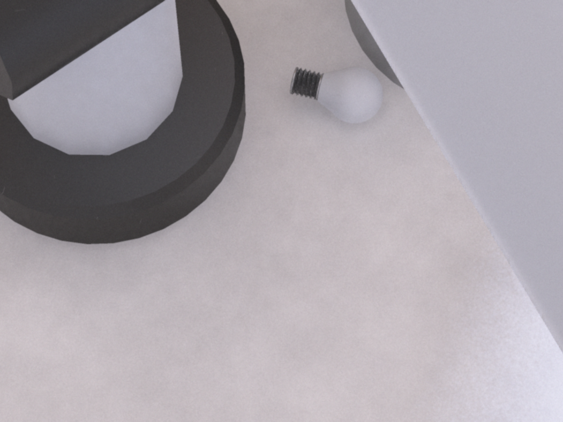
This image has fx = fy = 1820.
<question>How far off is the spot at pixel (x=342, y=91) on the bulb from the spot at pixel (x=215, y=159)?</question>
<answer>I'd say 6.2cm.</answer>
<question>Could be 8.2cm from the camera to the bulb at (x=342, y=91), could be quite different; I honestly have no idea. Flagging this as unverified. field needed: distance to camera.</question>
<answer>About 74.1cm from the camera.</answer>
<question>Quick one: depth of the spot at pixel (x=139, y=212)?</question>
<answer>It's roughly 71.1cm from the lens.</answer>
